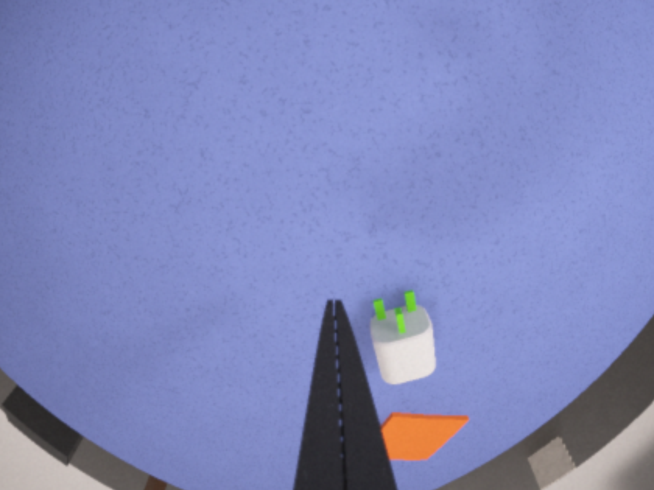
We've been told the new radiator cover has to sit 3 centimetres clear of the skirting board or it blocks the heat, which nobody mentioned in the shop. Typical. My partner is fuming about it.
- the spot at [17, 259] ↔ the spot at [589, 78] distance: 53.3 centimetres
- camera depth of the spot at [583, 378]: 28.5 centimetres
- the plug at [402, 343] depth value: 18.7 centimetres
